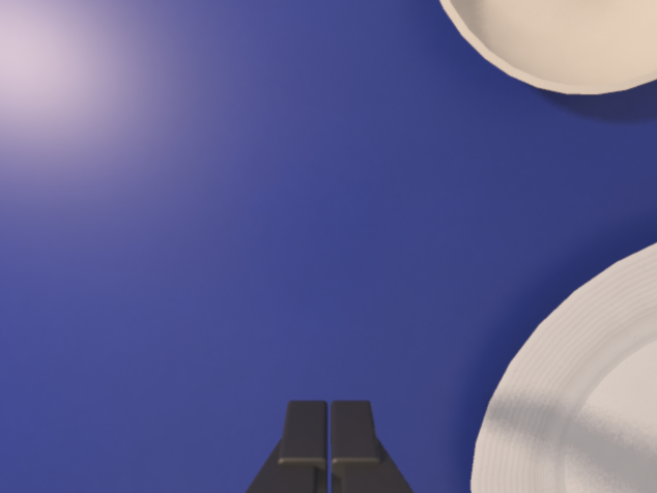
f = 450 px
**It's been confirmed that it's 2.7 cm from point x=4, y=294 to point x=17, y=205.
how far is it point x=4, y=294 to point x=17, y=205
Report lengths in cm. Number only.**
2.7

